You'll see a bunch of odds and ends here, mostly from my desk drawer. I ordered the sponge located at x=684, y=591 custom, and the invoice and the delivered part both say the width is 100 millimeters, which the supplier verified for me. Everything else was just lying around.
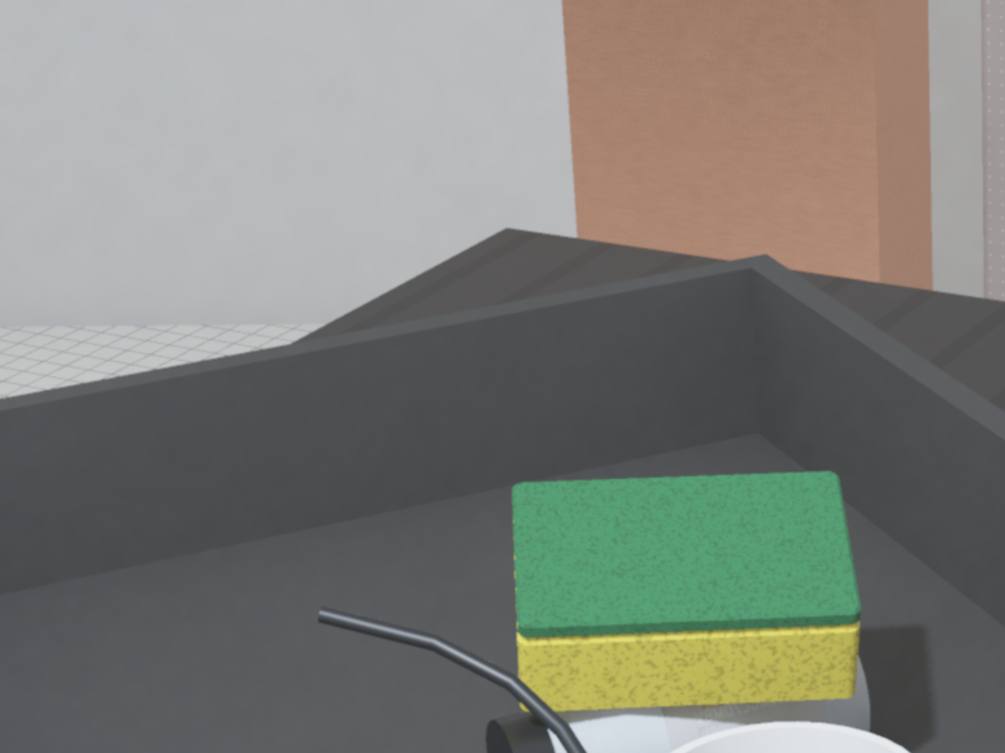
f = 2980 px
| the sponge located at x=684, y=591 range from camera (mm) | 874 |
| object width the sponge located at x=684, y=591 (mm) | 100 |
